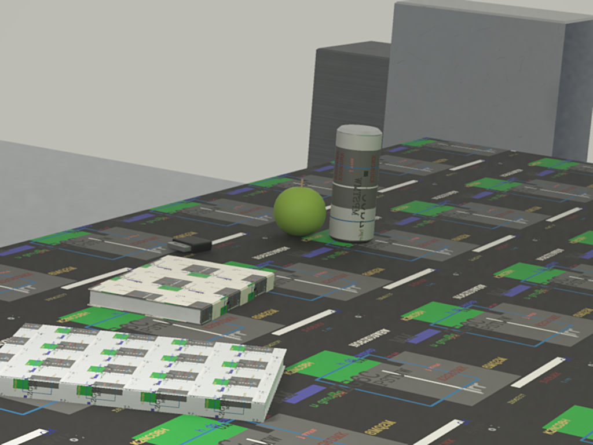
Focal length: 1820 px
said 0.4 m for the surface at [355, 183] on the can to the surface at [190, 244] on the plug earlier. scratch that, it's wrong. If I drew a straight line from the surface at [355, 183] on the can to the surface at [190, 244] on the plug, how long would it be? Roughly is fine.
0.2 m

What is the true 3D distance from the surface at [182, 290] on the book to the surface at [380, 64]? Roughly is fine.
2.4 m

